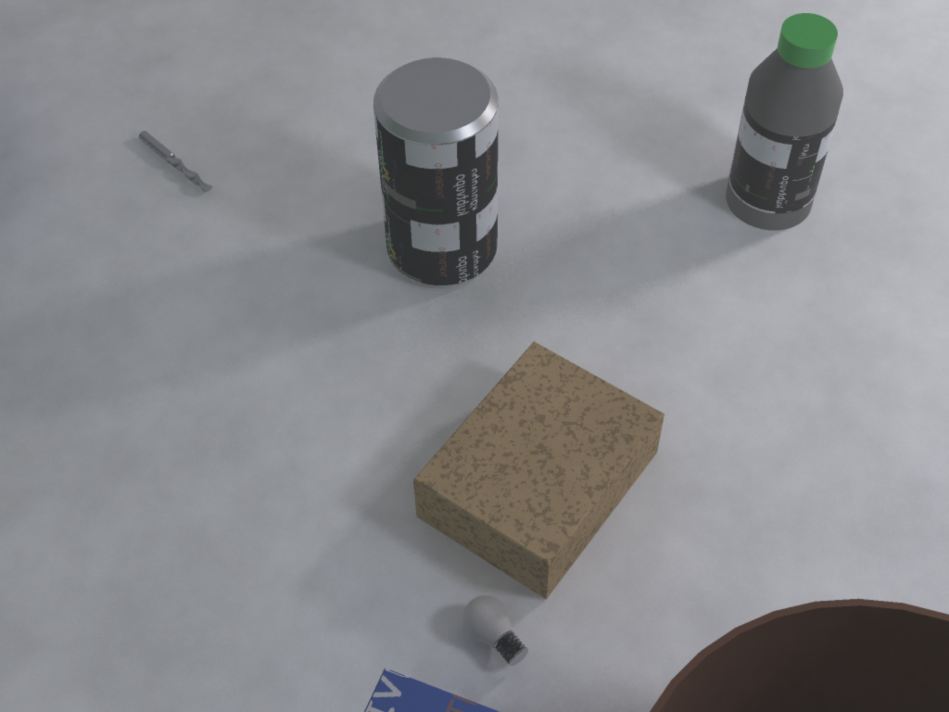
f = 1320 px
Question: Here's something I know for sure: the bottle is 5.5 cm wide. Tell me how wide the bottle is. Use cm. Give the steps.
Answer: True size ≈ 5.5 cm (from the question)
Answer: 5.5 cm
